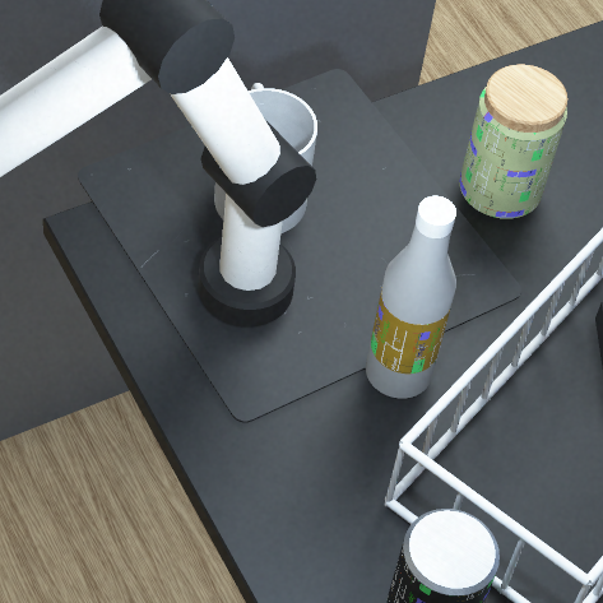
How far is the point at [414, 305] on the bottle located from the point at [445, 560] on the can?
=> roughly 0.22 metres
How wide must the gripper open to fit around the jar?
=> roughly 0.08 metres
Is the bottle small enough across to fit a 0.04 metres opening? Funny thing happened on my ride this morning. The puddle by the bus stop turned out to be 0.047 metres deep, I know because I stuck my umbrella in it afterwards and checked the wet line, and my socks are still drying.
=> no
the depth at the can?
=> roughly 1.32 metres
